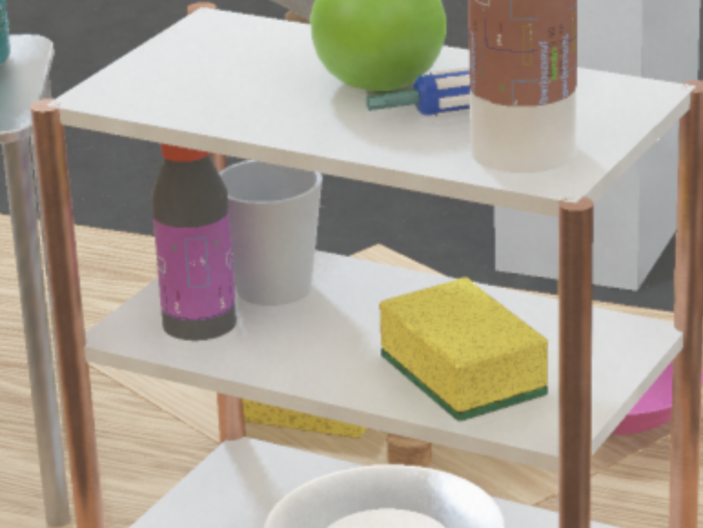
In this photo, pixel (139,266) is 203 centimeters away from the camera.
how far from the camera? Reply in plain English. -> Relative to the camera, pixel (139,266) sits at a depth of 203 centimeters.
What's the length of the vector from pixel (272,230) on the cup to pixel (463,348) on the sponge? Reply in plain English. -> A straight line from pixel (272,230) on the cup to pixel (463,348) on the sponge would be 18 centimeters long.
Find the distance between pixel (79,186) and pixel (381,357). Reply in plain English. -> A straight line from pixel (79,186) to pixel (381,357) would be 245 centimeters long.
